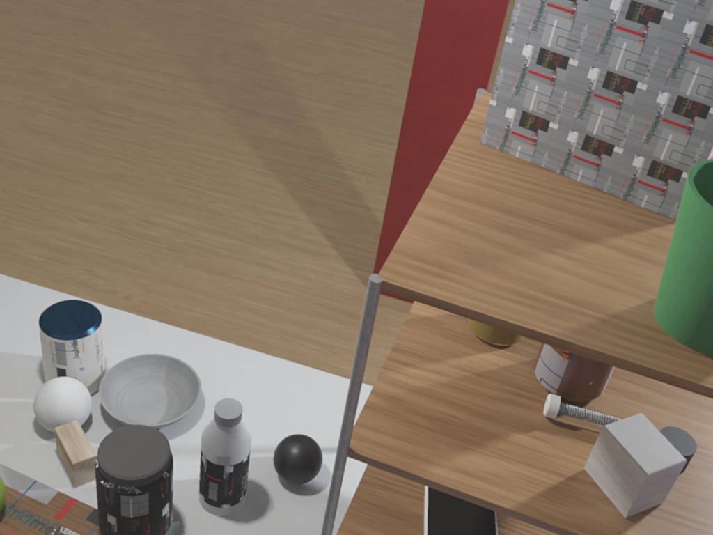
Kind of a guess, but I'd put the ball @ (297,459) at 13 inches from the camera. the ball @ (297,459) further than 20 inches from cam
yes
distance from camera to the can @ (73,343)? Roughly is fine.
41 inches
